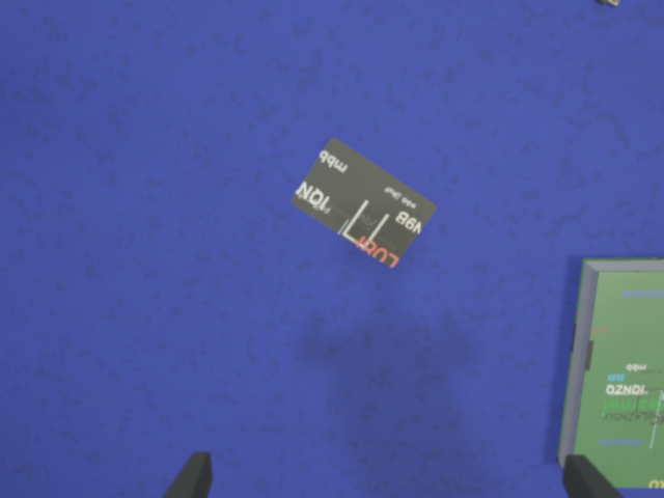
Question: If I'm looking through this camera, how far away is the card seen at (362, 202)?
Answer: 0.381 meters

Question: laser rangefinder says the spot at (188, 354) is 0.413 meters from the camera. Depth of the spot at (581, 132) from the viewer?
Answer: 0.354 meters

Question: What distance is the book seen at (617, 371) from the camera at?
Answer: 0.377 meters

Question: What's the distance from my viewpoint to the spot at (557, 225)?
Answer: 0.373 meters

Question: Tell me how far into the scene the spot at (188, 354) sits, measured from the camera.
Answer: 0.413 meters

